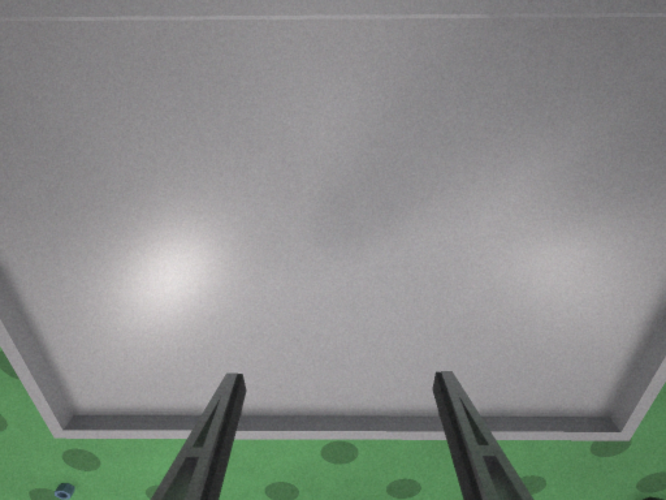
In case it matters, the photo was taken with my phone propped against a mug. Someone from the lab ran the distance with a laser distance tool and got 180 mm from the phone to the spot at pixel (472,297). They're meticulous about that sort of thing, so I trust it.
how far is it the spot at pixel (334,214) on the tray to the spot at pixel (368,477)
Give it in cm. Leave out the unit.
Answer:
21.3
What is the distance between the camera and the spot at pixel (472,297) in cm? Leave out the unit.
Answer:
18
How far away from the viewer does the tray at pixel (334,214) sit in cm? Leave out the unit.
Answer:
15.9
